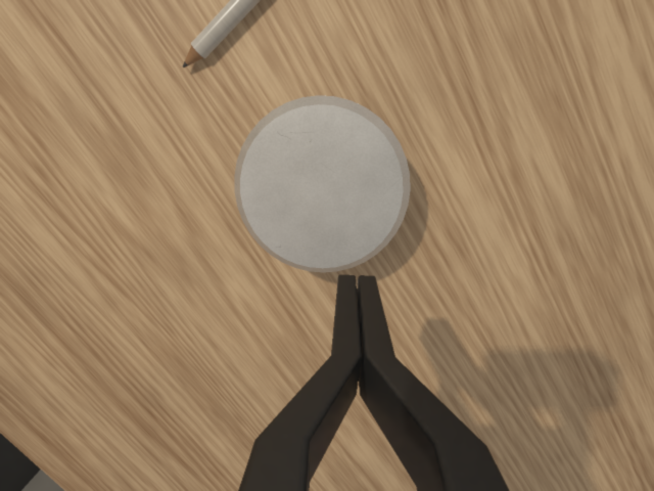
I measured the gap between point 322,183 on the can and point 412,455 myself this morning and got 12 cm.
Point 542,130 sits 18.8 cm from the camera.
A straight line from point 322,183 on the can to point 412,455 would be 12 cm long.
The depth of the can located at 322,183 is 16.7 cm.
